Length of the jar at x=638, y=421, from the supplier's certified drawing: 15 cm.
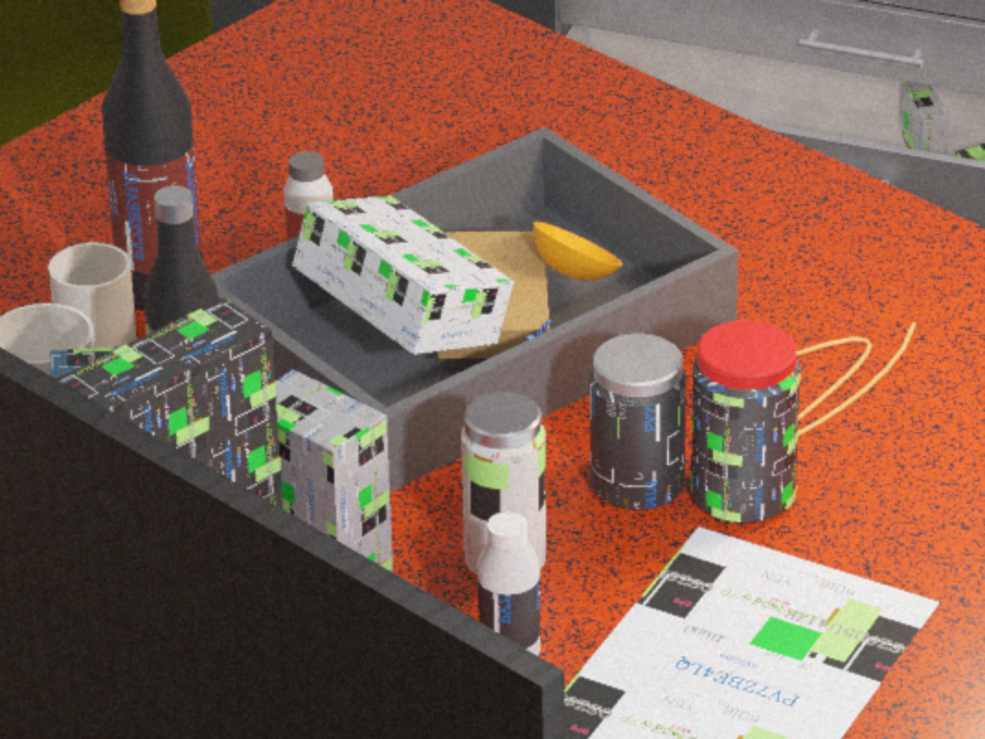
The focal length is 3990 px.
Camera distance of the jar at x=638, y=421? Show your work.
Physical size ≈ 15.0 cm (your figure)
Opposite edges: (638, 335), (638, 510)
Size in pixels = 510 − 335 = 175 px
Depth = focal length × physical size / size in pixels = 3990 × 15.0 / 175 = 342.0 cm
